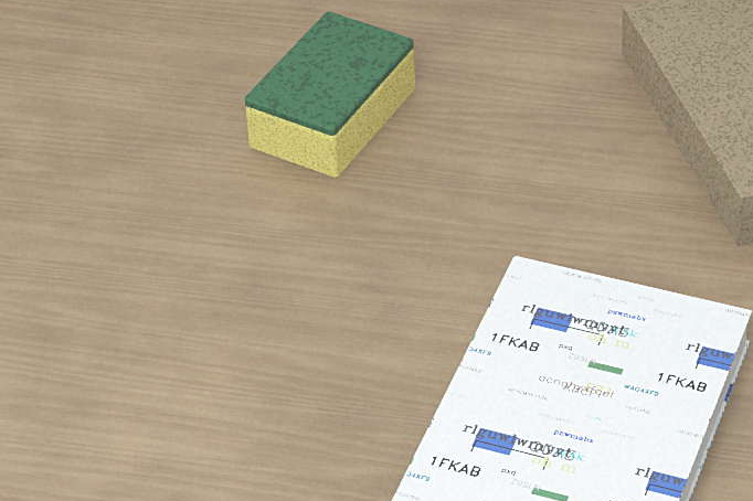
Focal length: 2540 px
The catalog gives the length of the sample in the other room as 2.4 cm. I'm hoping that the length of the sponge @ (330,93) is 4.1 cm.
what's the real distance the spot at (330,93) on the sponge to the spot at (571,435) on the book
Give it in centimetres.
26.2 cm.
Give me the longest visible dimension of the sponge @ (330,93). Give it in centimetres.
9.3 cm.
